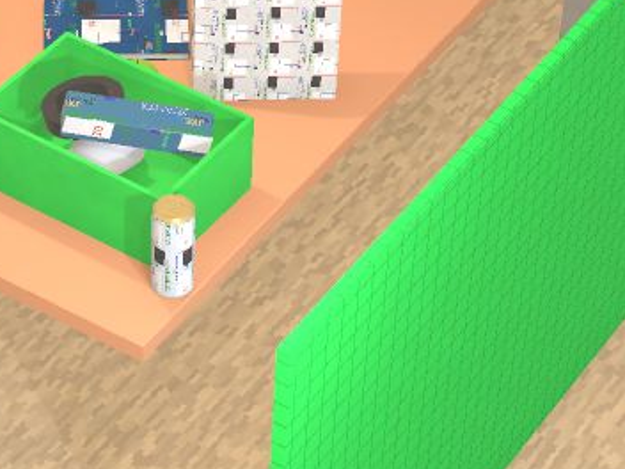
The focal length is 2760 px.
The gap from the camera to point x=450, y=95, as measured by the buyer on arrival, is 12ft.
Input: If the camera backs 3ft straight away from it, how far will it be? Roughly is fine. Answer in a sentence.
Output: That would be 15ft.
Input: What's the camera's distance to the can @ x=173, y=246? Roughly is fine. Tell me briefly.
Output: 8ft.
